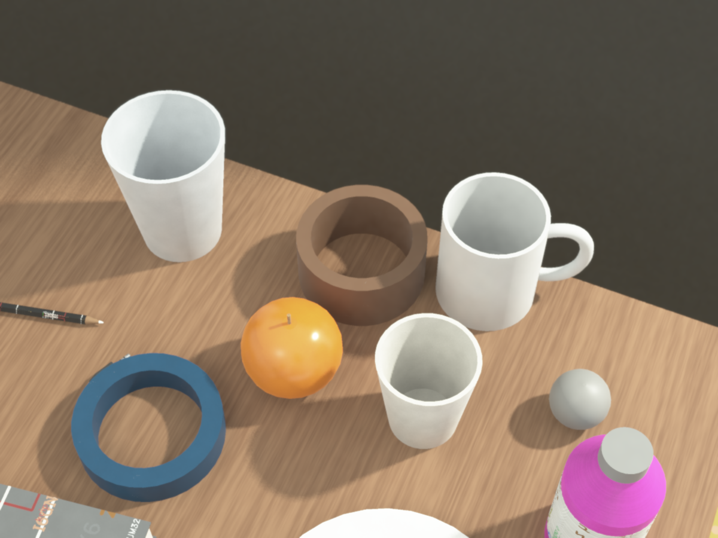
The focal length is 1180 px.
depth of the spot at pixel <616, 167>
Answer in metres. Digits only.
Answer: 1.169
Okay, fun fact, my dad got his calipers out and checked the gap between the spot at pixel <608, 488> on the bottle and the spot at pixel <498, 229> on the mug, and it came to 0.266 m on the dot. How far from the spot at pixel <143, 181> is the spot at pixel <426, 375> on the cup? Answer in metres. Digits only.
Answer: 0.242
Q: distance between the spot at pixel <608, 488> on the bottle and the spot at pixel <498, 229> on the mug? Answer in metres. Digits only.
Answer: 0.266
